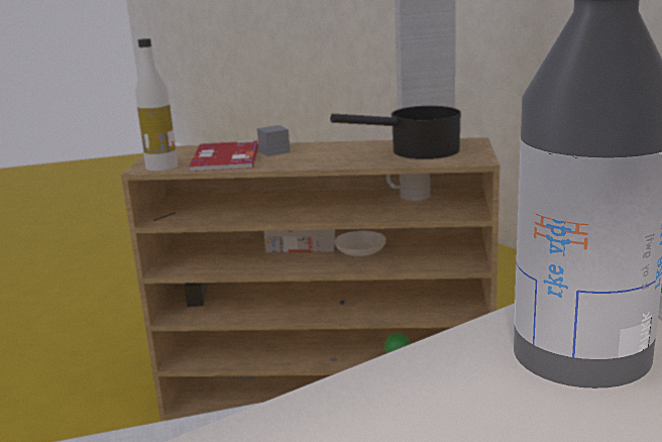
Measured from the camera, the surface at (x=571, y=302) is 33.4 centimeters away.
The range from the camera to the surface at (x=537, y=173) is 32.9 centimeters.
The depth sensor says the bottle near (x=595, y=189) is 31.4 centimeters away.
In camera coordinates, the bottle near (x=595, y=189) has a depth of 31.4 centimeters.
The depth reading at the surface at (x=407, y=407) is 34 centimeters.
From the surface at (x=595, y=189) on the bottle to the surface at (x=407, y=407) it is 12.4 centimeters.
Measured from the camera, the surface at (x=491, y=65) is 293.6 centimeters away.
